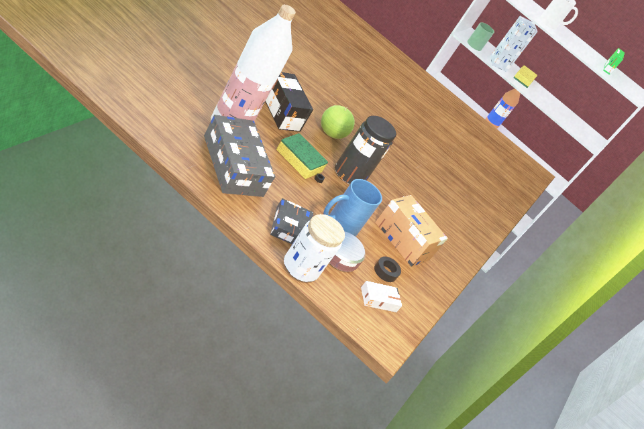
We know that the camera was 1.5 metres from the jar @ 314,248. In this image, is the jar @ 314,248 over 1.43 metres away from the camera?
Yes
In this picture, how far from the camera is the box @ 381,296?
1.61 metres
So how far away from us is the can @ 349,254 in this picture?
1.63 metres
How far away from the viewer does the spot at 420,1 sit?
4.47 metres
